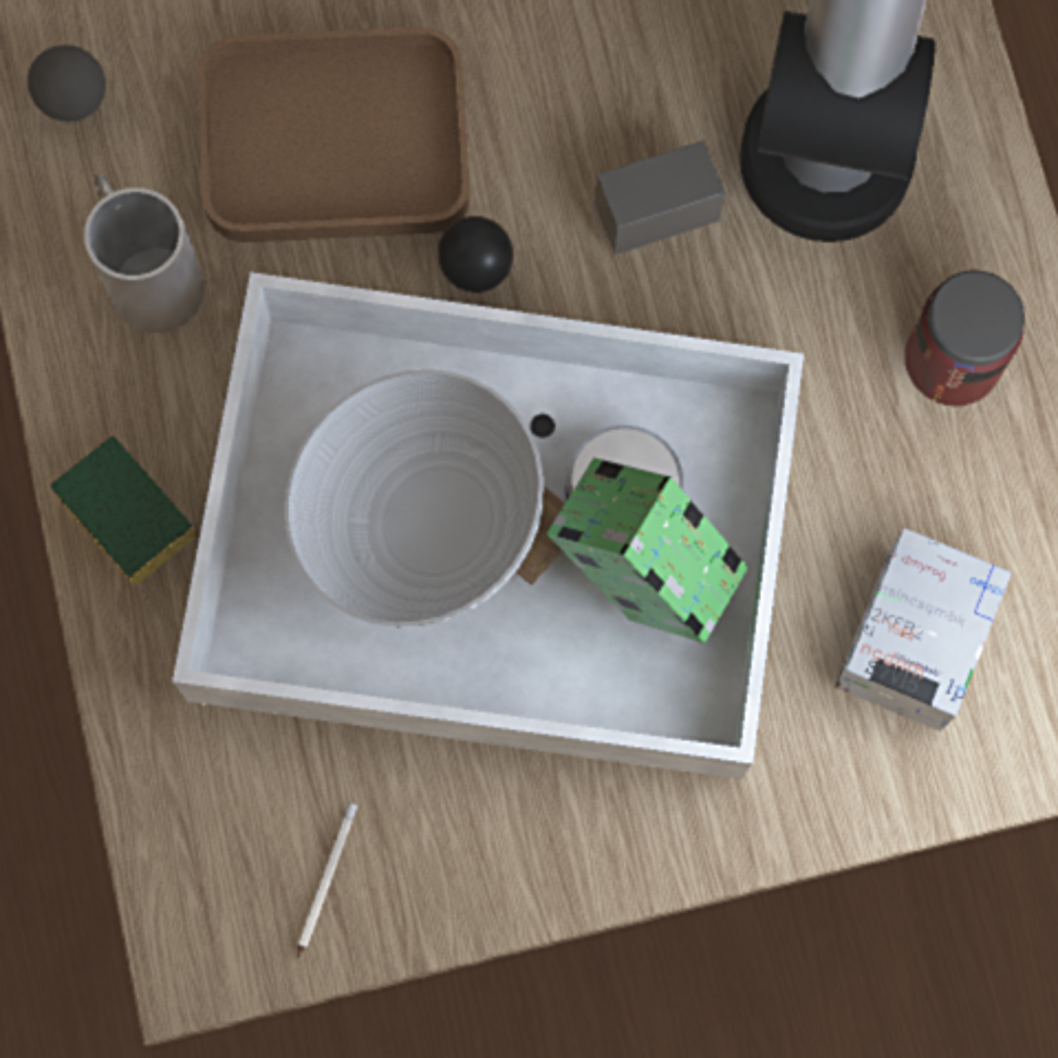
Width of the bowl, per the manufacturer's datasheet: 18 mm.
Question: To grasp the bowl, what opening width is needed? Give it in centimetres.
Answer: 18 mm can't be right. It looks like about 18cm.

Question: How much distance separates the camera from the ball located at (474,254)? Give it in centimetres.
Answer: about 175cm

